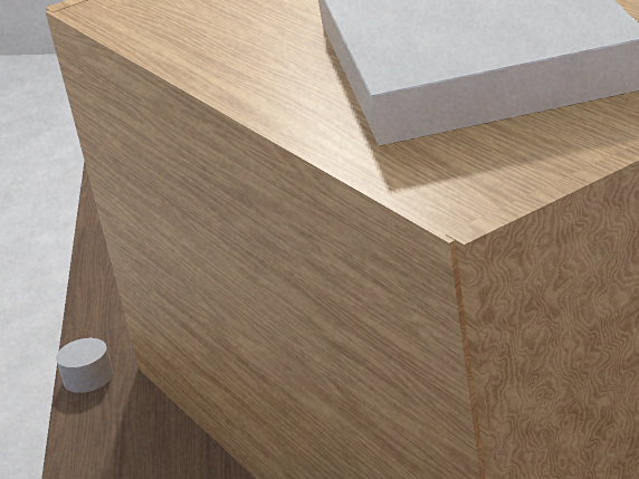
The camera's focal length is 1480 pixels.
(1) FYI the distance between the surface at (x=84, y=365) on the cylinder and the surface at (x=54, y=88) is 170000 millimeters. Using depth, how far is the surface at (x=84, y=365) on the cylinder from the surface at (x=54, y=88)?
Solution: That 170000 millimeters doesn't fit this picture. I'd estimate 2599 millimeters.
